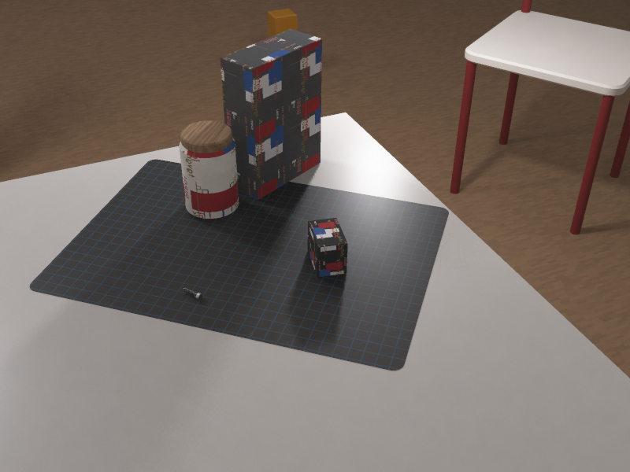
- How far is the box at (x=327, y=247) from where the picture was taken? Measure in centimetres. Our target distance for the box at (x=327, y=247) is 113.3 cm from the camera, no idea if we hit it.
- The depth is 100 cm.
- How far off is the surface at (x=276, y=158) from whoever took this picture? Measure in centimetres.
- It's 117.4 cm away.
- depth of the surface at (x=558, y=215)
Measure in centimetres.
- About 227.4 cm from the camera.
